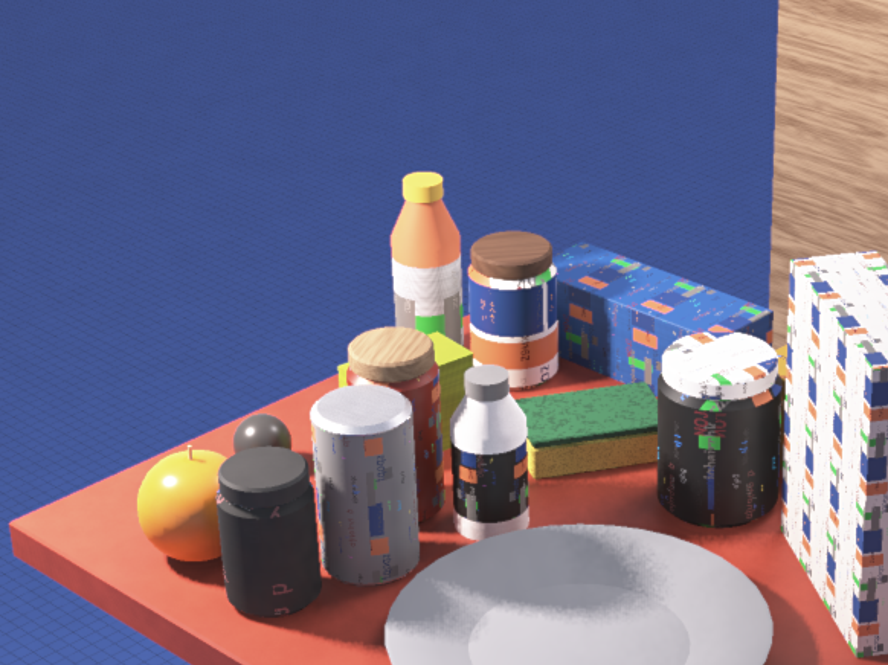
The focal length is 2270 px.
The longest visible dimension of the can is 13 centimetres.
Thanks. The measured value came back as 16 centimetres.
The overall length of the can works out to 16 centimetres.
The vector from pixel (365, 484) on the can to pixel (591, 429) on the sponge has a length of 26 centimetres.
